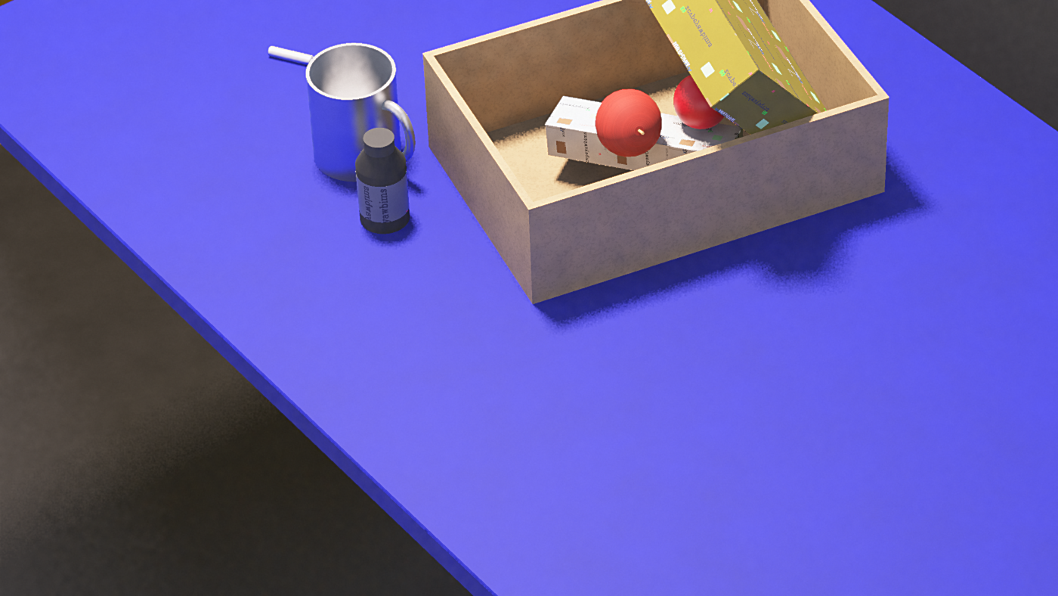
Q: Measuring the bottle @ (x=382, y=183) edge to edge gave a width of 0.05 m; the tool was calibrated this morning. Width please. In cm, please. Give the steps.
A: Physical span ≈ 5.0 cm (given)
No estimate is needed, so the answer is 5.0 cm.
